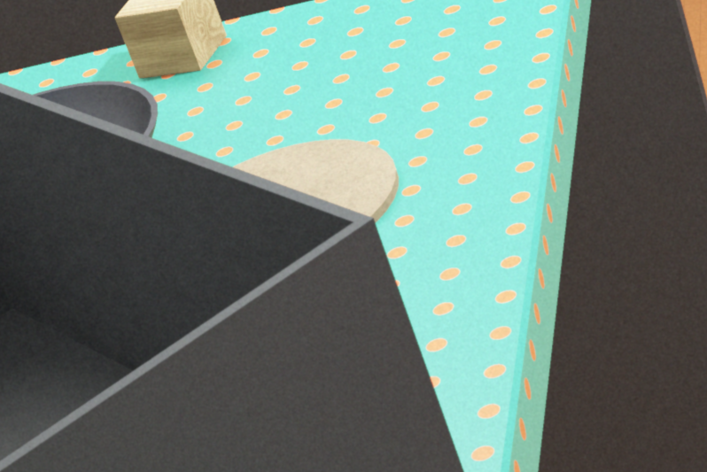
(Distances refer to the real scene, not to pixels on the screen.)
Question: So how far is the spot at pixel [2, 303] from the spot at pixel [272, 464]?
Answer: approximately 12.1 in

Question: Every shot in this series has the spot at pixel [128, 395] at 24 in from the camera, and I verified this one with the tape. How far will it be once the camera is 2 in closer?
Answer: 22 in

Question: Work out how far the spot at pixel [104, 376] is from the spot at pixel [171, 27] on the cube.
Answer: approximately 10.3 in

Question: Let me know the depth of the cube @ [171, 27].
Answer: approximately 42.2 in

